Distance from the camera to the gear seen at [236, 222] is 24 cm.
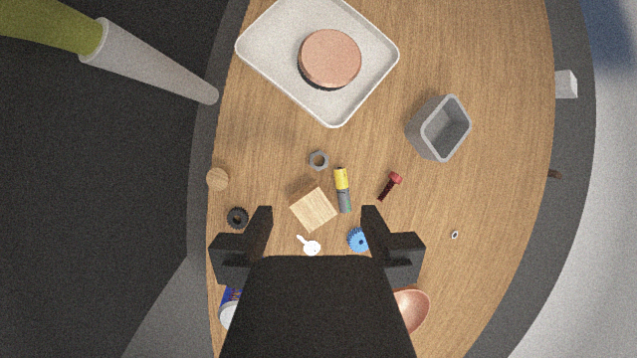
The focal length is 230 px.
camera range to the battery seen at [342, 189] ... 24.3 cm
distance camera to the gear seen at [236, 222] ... 24 cm
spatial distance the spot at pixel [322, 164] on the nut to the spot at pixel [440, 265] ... 24.8 cm
